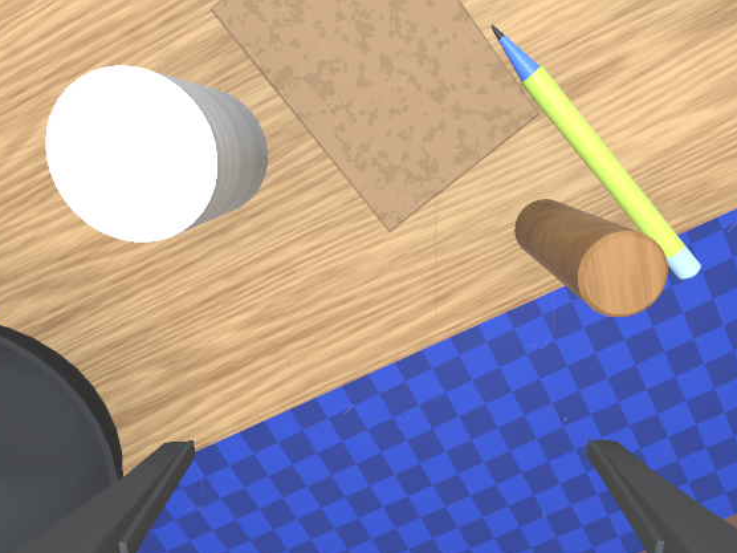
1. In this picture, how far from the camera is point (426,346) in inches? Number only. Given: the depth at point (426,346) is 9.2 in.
9.2
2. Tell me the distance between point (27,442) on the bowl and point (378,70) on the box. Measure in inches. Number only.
9.2
